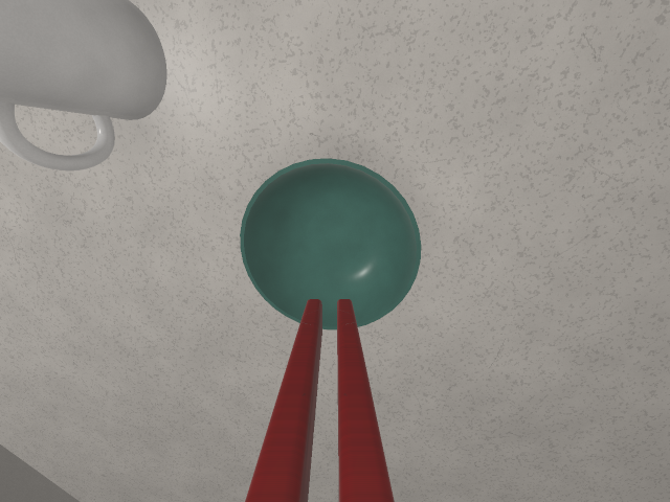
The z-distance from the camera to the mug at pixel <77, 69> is 14 cm.
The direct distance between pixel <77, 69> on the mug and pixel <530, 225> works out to 31 cm.
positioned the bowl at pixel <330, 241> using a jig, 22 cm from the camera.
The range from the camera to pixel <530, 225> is 20 cm.
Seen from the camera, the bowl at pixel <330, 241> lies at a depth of 22 cm.
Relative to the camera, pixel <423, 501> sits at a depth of 34 cm.
